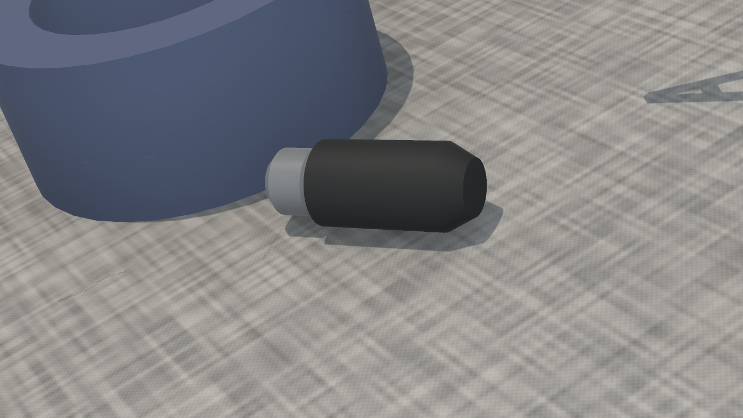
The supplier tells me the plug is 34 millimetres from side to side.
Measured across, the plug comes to 34 millimetres.
